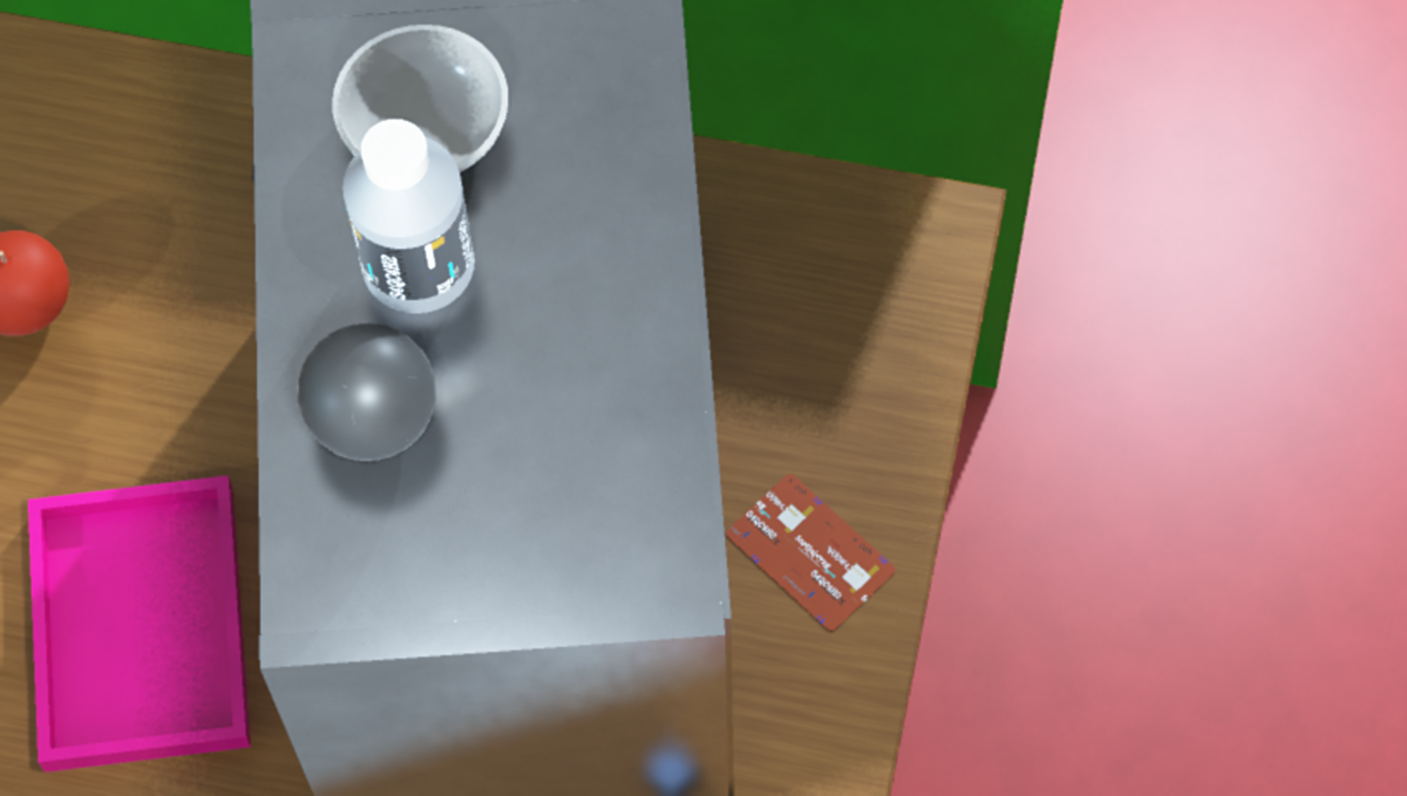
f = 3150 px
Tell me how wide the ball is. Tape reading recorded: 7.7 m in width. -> That 7.7 m doesn't fit this picture. I'd estimate 0.06 m.
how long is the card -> around 0.08 m
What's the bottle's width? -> around 0.05 m
